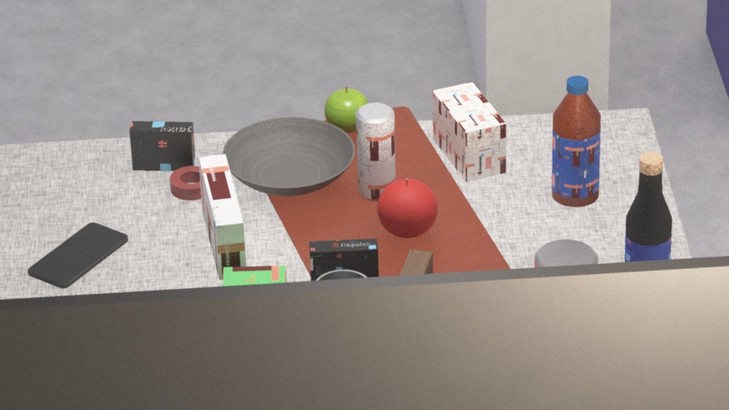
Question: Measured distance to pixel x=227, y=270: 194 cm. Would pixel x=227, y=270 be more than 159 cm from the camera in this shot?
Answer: Yes.

